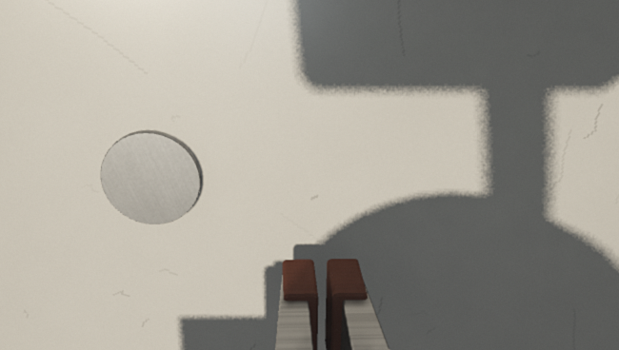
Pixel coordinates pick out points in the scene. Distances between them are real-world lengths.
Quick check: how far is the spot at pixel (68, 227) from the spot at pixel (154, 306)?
31 mm
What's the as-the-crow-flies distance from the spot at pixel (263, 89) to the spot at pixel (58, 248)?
68 mm
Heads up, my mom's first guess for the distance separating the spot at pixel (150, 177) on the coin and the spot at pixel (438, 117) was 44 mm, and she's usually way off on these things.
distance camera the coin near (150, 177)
131 mm
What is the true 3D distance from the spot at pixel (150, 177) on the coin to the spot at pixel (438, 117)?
69 mm
